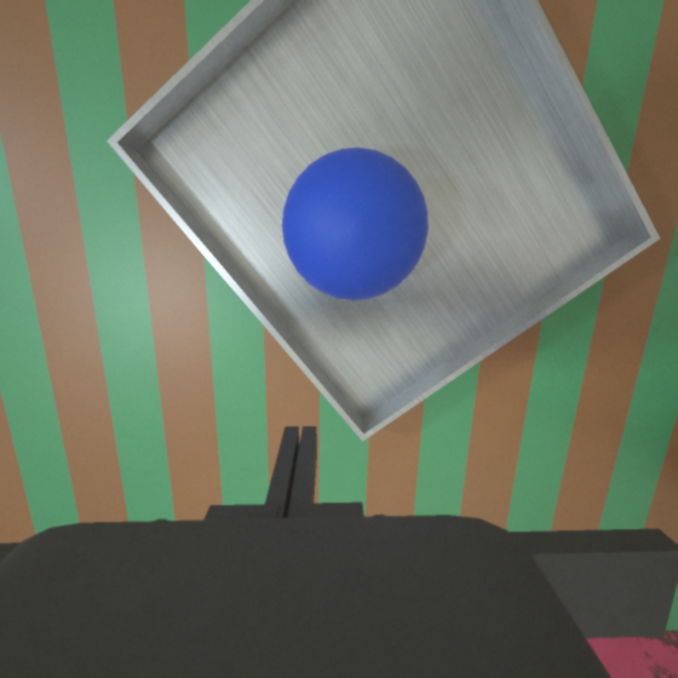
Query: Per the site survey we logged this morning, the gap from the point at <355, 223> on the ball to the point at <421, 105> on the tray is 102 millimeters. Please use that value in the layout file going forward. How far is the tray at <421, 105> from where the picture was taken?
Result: Approx. 200 millimeters
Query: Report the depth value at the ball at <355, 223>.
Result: Approx. 148 millimeters
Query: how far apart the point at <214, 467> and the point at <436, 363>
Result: Approx. 170 millimeters
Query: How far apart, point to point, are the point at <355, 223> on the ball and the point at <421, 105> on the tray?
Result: 102 millimeters
